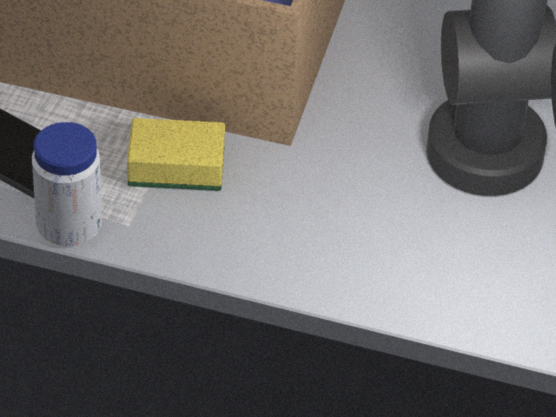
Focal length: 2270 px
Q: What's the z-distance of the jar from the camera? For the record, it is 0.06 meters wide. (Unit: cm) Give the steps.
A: True size ≈ 6.0 cm, as given
Opposite edges: (34, 185), (100, 182)
Apparent size = √((100 − 34)² + (185 − 182)²) = 66 px
Depth = focal length × true size / apparent size = 2270 × 6.0 / 66 = 206.4 cm
